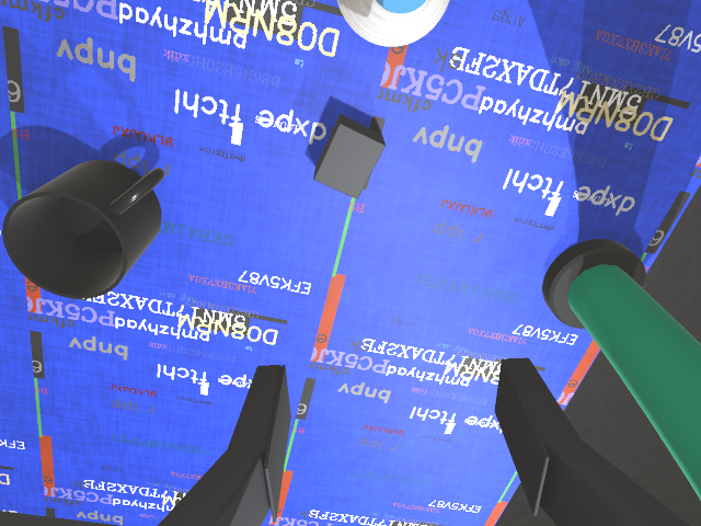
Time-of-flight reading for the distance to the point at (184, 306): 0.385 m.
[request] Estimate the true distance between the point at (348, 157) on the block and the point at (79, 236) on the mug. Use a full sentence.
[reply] As the crow flies, the point at (348, 157) on the block to the point at (79, 236) on the mug is 0.209 m.
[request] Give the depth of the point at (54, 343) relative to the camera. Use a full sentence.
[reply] The z-distance from the camera to the point at (54, 343) is 0.4 m.
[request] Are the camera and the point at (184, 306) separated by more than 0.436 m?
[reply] No
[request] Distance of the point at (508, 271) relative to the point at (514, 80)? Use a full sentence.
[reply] From the point at (514, 80) to the point at (508, 271) it is 0.142 m.
